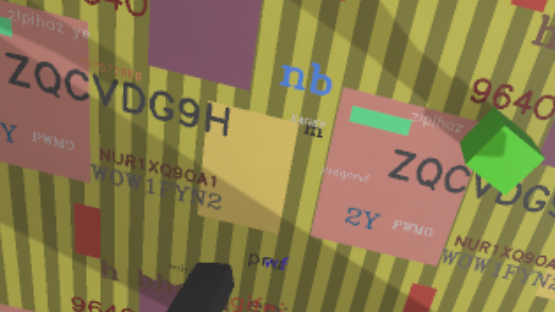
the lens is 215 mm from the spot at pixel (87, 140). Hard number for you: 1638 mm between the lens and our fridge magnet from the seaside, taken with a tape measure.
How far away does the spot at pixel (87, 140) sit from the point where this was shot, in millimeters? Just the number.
215
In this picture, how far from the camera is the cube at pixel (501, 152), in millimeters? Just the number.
143
